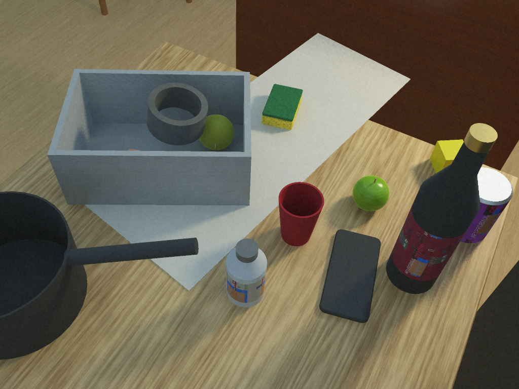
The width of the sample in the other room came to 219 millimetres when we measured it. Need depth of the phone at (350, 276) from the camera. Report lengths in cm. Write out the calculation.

Actual span ≈ 7.2 cm
Edges: (327, 270), (374, 281)
Span in the image = √((374 - 327)² + (281 - 270)²) = 48 px
Focal length ≈ 520 px
Distance from the camera = focal length · actual span / span in the image = 520 · 7.2 / 48 = 78.0 cm
